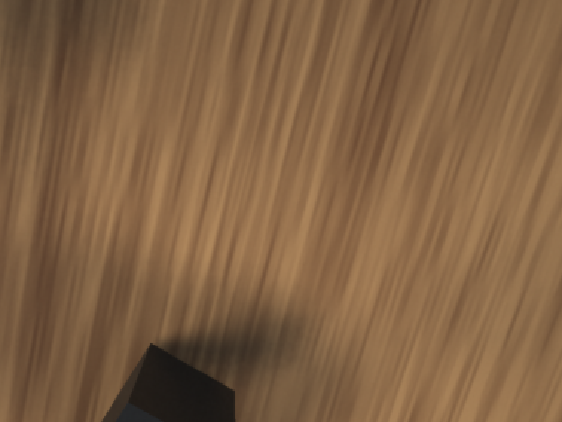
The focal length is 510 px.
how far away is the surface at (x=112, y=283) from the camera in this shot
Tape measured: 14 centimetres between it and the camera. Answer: The camera sees the surface at (x=112, y=283) at a depth of 14 centimetres.
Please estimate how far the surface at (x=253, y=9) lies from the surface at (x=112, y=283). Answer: The 3D distance between the surface at (x=253, y=9) and the surface at (x=112, y=283) comes to 8.2 centimetres.
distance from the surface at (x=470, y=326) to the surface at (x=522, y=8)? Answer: A string stretched from the surface at (x=470, y=326) to the surface at (x=522, y=8) would measure 8.6 centimetres.
